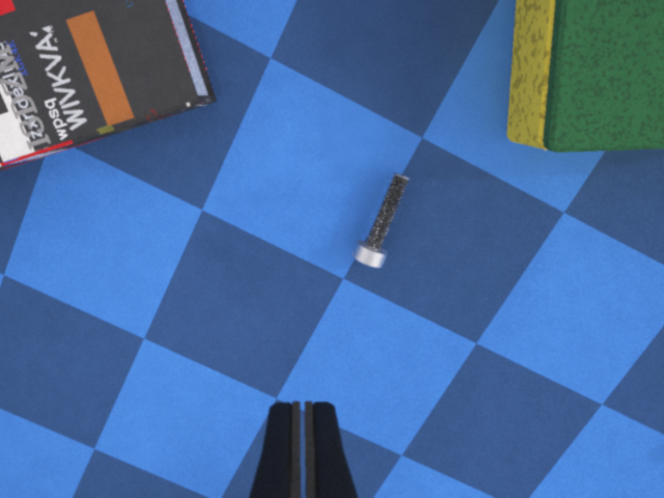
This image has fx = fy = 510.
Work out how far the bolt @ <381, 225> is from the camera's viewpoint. 6.9 in.
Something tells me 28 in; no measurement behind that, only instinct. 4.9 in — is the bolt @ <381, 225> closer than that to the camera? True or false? False.
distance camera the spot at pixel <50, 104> 5.7 in.
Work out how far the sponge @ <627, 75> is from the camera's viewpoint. 5.4 in.
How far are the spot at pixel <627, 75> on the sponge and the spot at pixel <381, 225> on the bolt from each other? 3.1 in.
